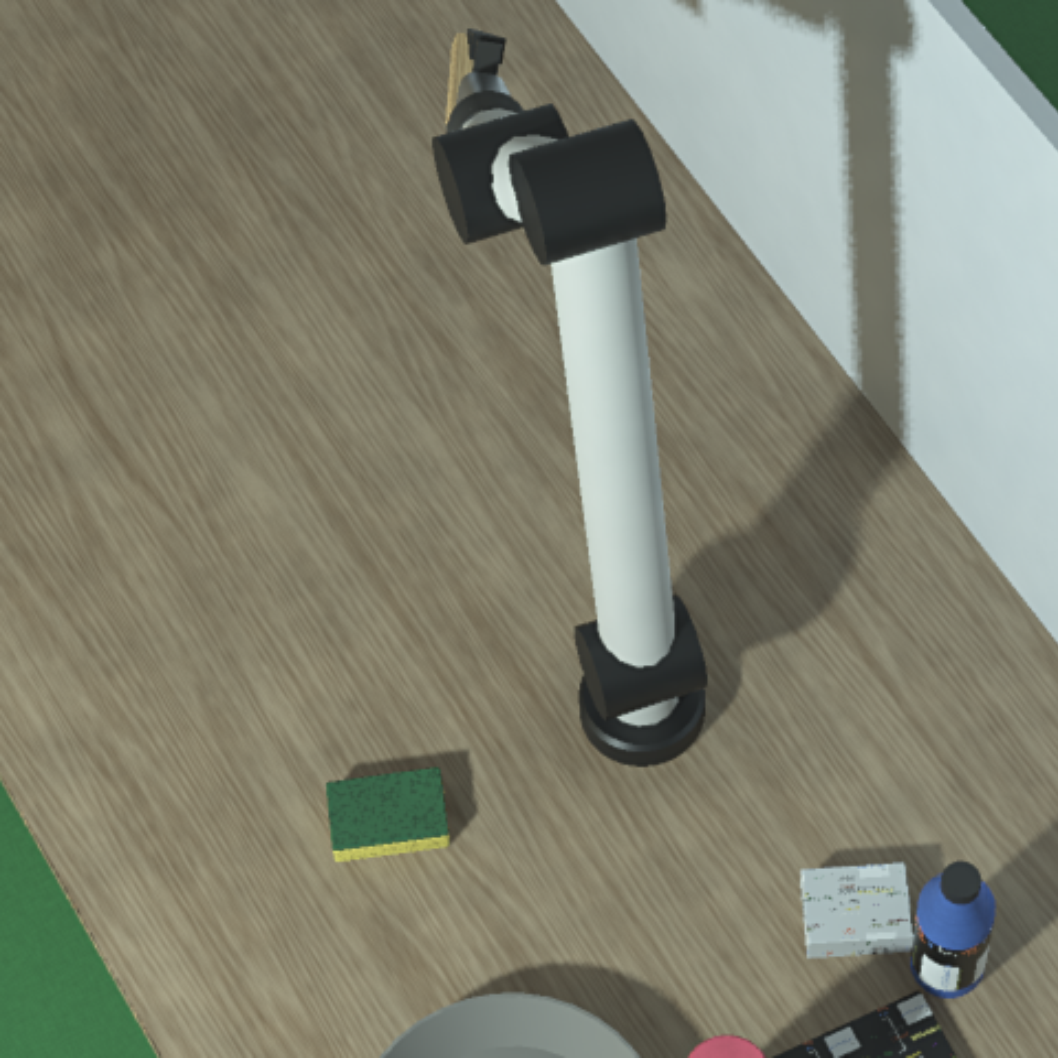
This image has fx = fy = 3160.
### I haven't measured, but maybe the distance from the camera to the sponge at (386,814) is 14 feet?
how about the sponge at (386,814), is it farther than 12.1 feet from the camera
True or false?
False.

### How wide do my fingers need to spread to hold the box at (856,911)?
About 0.3 feet.

